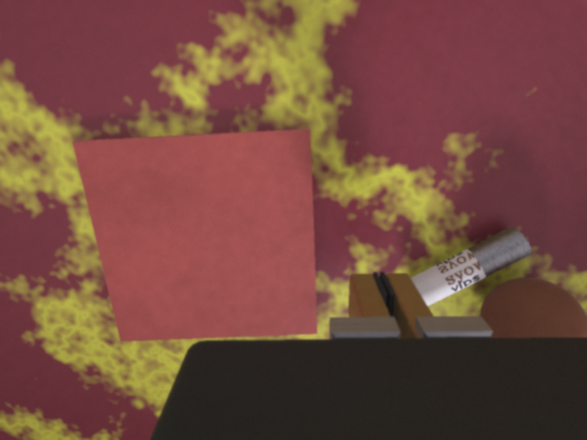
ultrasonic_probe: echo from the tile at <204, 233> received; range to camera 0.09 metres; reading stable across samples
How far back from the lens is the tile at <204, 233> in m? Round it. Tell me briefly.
That's 0.09 metres.

